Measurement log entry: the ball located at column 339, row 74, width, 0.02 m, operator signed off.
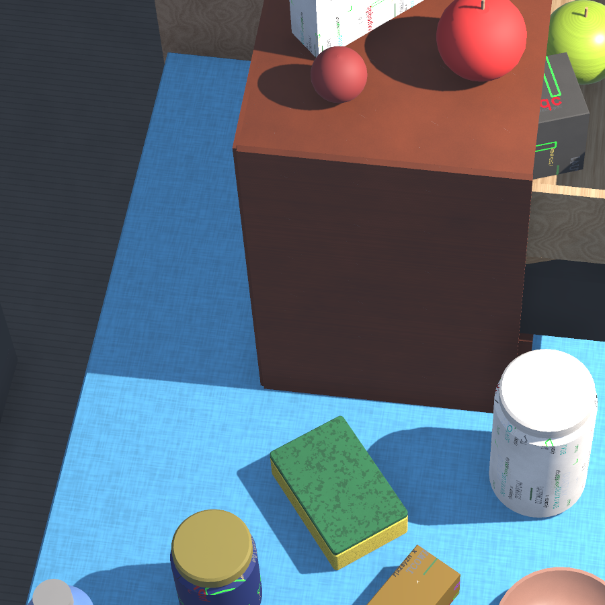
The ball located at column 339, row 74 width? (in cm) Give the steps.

Real span = 2.0 cm, as given
There's nothing to calculate: the width is 2.0 cm.
